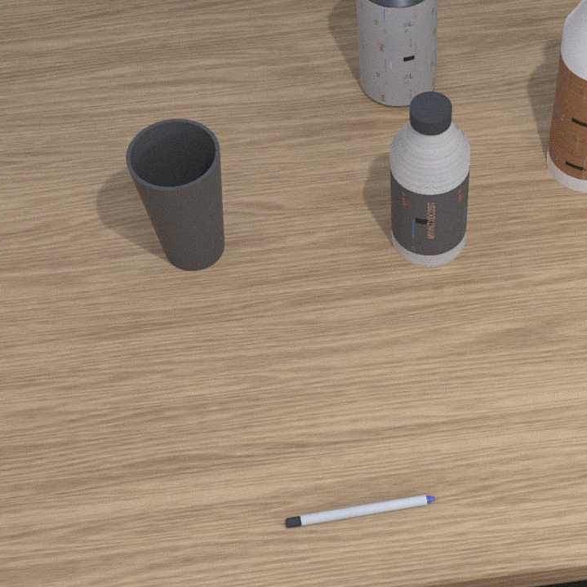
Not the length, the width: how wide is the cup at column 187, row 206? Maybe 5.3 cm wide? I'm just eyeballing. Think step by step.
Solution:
Distance from the camera ≈ 94.2 cm
Opposite edges: (146, 210), (220, 178)
Size in the image = √((220 − 146)² + (210 − 178)²) = 81 px
Focal length ≈ 1300 px
Real size = distance from the camera × size in the image ÷ focal length = 94.2 × 81 ÷ 1300 = 5.9 cm
